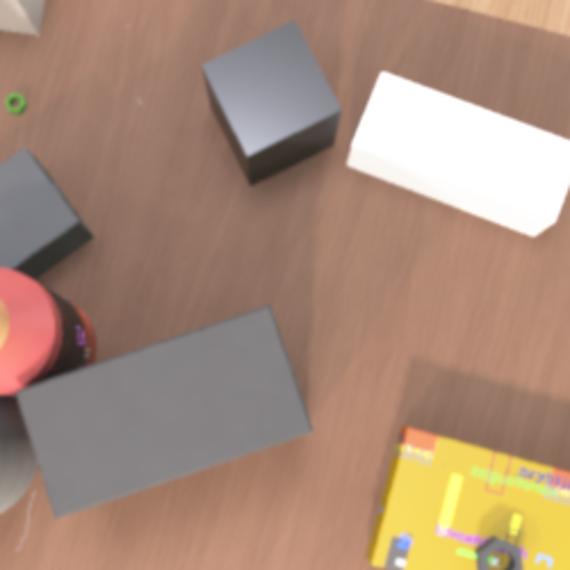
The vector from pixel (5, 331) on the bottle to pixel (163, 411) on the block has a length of 7 cm.
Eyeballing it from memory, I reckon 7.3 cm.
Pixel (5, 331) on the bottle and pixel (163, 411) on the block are 7 cm apart.
